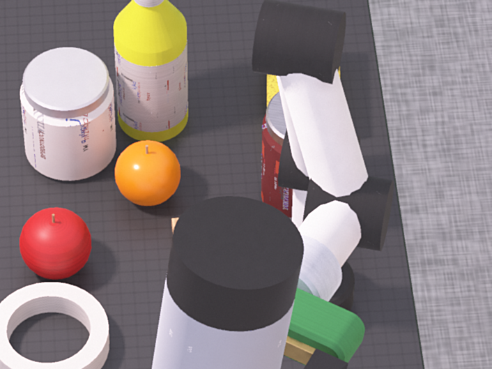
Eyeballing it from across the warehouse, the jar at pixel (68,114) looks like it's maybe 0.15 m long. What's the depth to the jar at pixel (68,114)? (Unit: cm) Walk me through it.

Real size: about 12.6 cm
Edge pixels: (64, 47), (72, 180)
Size in the image = sqrt((72 - 64)^2 + (180 - 47)^2) = 133 px
Focal length: about 2550 px
Depth = focal length * real size / size in the image = 2550 * 12.6 / 133 = 241.6 cm
